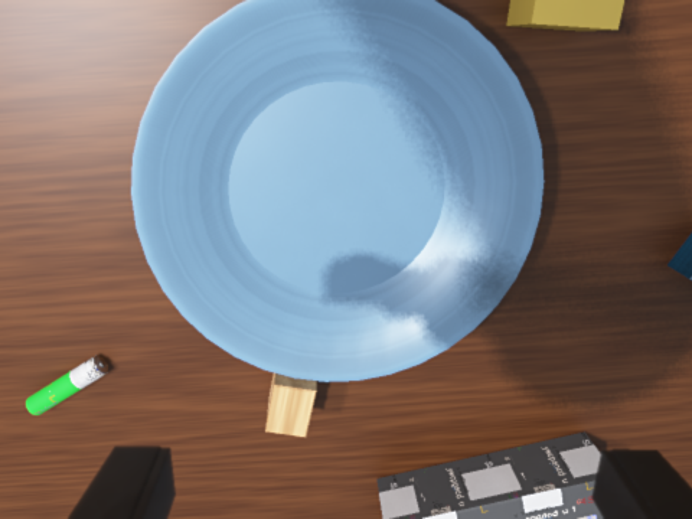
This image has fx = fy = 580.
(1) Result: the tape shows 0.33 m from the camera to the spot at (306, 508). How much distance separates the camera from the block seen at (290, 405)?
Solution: 0.27 m
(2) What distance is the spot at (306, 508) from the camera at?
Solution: 0.33 m
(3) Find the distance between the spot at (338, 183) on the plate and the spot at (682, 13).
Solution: 0.16 m
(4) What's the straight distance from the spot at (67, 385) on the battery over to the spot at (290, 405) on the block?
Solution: 0.11 m
